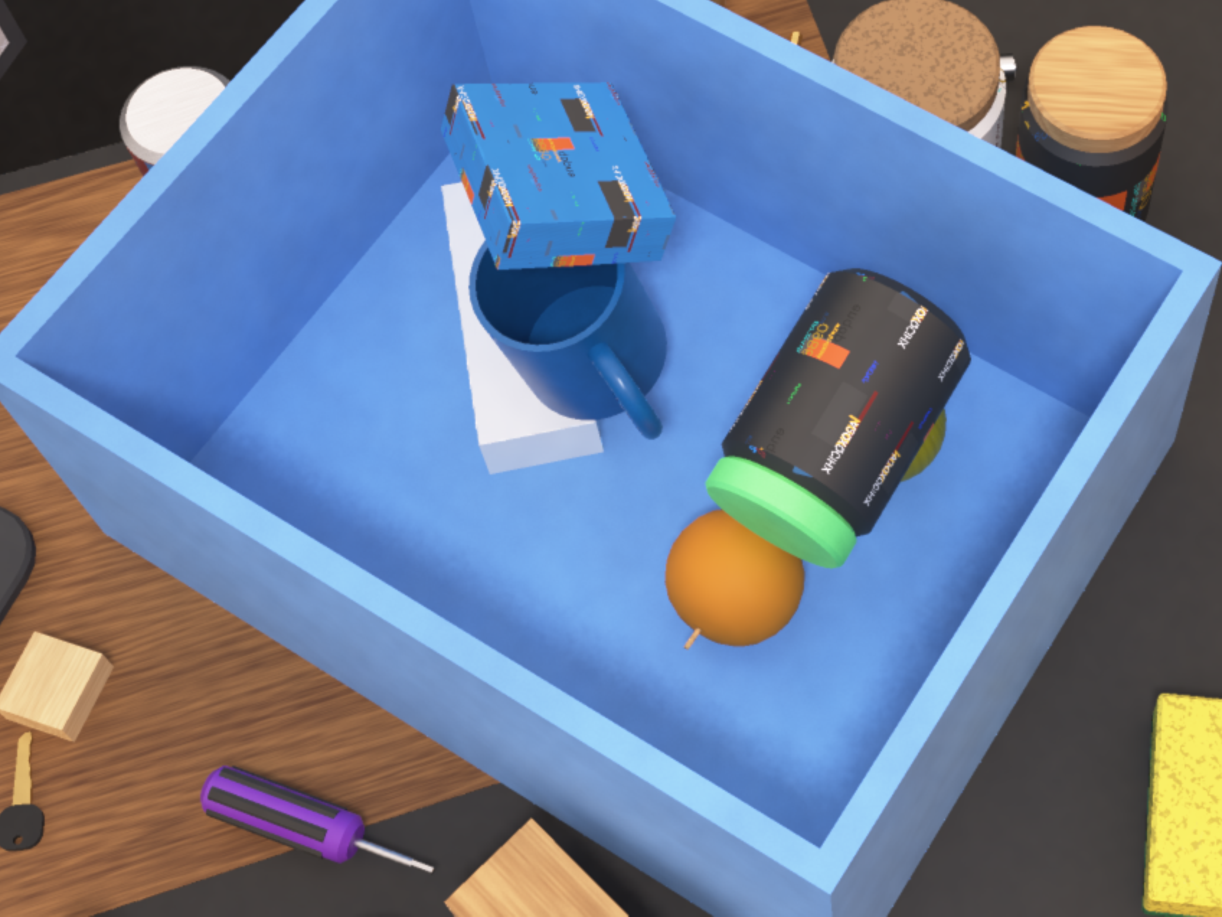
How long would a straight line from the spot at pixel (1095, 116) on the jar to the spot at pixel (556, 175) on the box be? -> 24.9 cm
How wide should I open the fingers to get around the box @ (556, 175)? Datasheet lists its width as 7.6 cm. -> 7.6 cm
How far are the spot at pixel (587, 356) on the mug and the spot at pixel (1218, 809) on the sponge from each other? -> 31.4 cm
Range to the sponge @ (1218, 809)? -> 89.2 cm
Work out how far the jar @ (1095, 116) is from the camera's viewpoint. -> 96 cm
